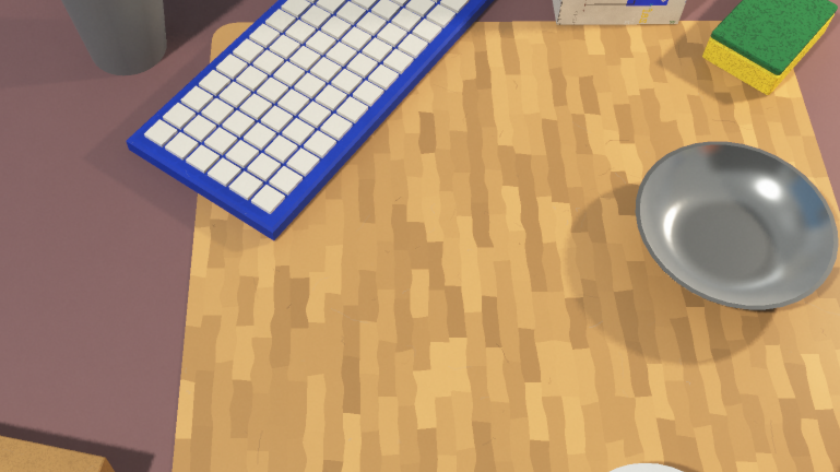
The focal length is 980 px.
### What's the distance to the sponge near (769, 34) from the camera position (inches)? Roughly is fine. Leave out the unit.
29

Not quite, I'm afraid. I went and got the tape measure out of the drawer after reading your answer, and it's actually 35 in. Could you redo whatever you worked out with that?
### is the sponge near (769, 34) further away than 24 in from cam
yep

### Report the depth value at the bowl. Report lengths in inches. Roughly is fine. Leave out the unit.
32

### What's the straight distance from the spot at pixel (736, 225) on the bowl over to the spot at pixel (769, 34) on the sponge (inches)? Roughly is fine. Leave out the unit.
8

